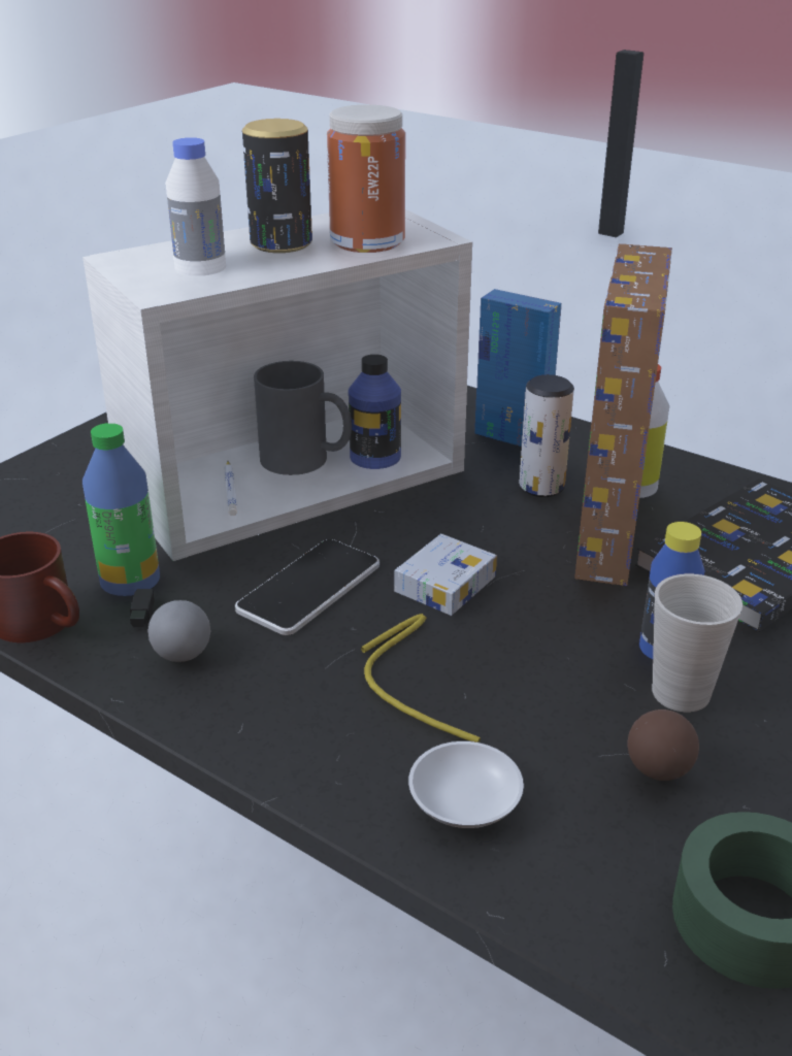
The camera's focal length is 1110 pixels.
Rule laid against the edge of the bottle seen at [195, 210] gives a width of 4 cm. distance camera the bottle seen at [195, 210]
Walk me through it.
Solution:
Real span ≈ 4.0 cm (from the question)
Edge pixels: (168, 209), (221, 204)
Span in the image = √((221 - 168)² + (209 - 204)²) = 53 px
Depth = focal length × real span / span in the image = 1110 × 4.0 / 53 = 83.8 cm
